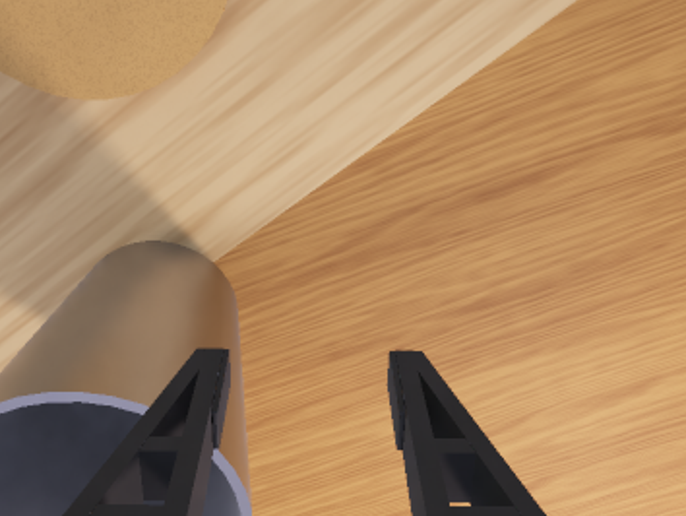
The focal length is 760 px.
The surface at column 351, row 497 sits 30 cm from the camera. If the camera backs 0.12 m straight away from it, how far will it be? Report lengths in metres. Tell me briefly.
It works out to 0.42 m.
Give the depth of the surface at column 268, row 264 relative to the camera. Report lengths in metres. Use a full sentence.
The depth of the surface at column 268, row 264 is 0.251 m.
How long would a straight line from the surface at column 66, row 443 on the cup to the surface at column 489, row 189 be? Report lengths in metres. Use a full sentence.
From the surface at column 66, row 443 on the cup to the surface at column 489, row 189 it is 0.151 m.
